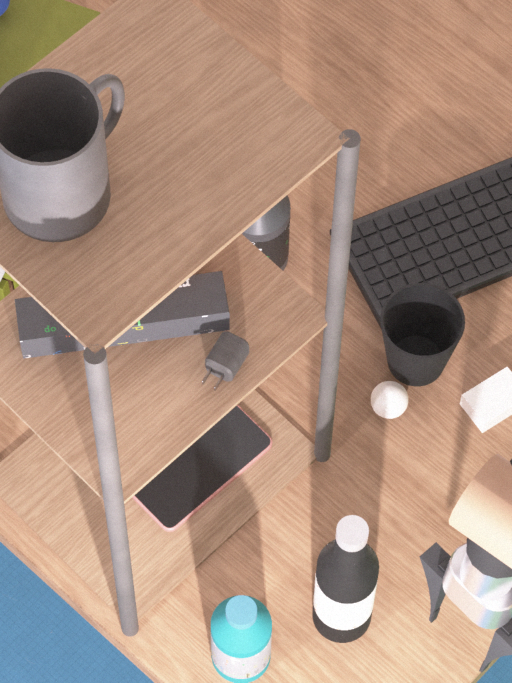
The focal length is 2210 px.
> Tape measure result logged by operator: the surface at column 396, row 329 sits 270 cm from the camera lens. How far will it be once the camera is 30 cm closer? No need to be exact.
240 cm
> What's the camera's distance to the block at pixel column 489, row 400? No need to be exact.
267 cm
